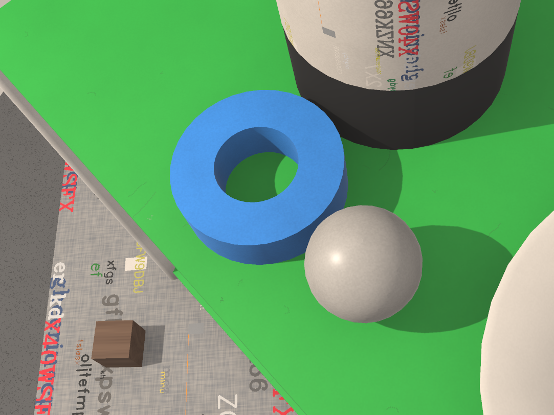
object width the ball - 3.8 centimetres.
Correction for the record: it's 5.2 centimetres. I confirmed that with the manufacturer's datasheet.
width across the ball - 5.2 centimetres.
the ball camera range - 29.7 centimetres.
